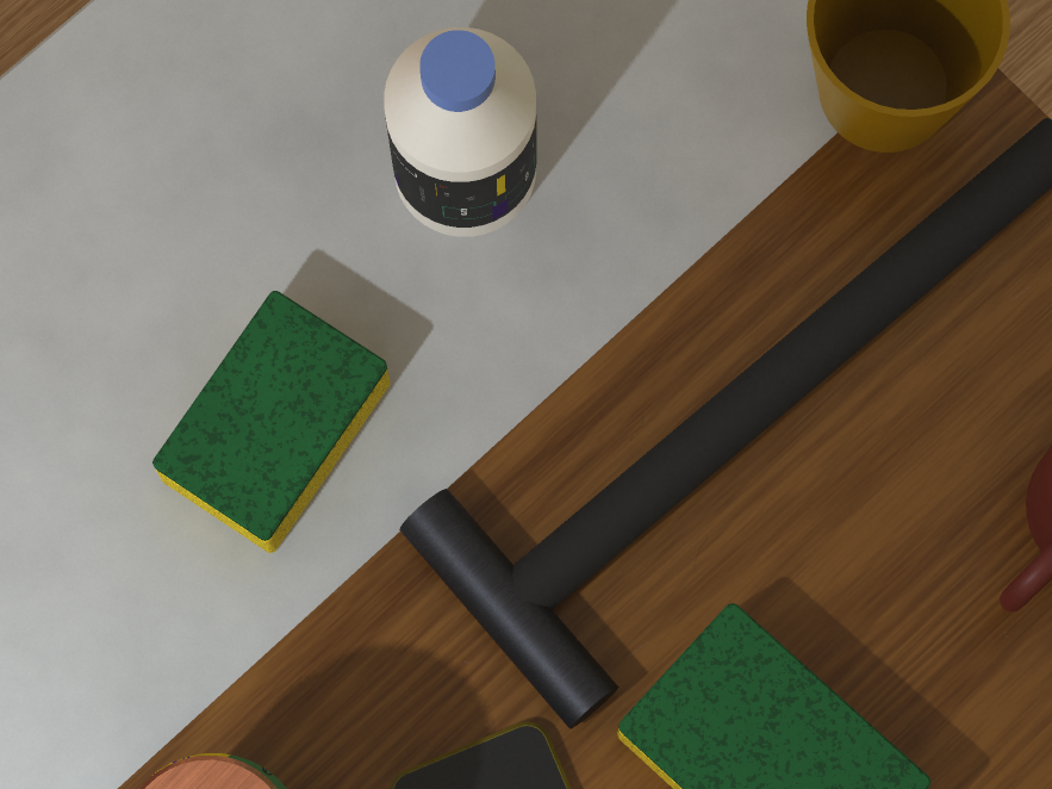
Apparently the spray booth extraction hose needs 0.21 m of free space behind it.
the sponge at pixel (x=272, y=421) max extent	0.09 m
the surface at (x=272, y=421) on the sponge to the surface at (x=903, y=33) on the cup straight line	0.33 m
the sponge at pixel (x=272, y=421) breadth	0.06 m
